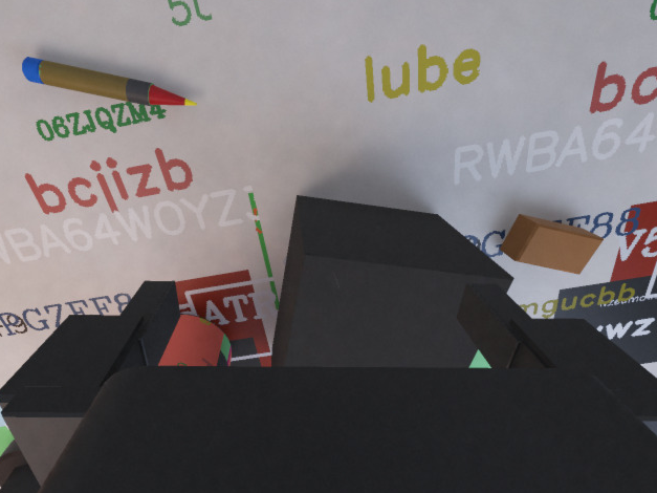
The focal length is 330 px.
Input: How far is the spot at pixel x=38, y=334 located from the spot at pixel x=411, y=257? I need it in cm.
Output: About 29.3 cm
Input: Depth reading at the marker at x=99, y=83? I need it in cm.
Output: About 16.8 cm
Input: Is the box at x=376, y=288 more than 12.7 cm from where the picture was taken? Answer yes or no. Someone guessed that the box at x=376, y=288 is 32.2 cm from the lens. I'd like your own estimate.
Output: Yes
